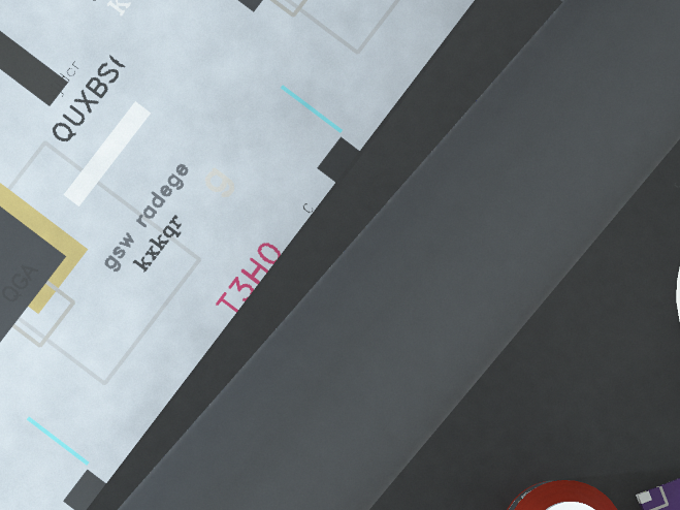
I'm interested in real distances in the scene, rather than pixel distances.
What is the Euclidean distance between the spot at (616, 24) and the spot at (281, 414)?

around 0.159 m

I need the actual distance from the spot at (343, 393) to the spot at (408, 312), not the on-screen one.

around 0.031 m

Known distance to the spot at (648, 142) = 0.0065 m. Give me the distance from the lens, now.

I think there's been a mix-up: it looks like 0.838 m, not 0.0065 m.

